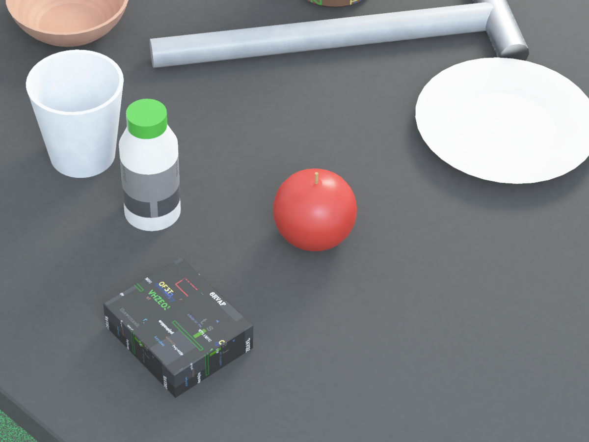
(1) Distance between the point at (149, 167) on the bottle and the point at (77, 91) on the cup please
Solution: 13.3 centimetres
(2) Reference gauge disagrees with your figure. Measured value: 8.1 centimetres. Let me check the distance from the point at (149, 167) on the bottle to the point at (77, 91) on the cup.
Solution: 8.1 centimetres
